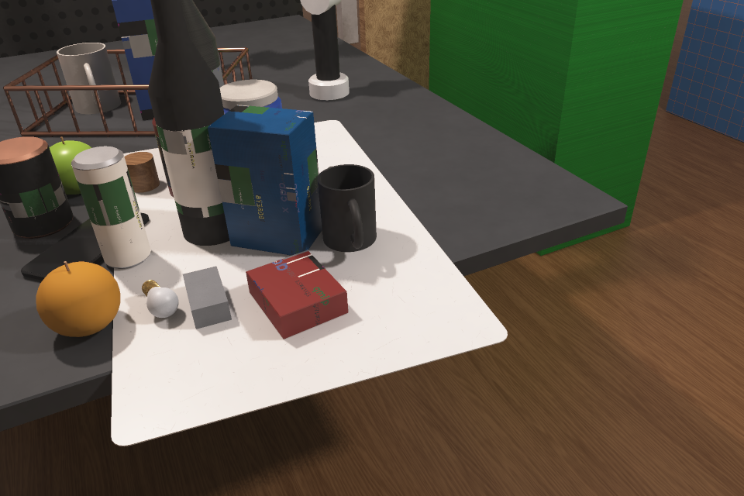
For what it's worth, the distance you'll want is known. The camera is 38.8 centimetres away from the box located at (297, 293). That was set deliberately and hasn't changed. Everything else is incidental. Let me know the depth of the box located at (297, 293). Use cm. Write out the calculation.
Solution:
Distance = 38.8 cm, as given
No estimate is needed, so the answer is 38.8 cm.
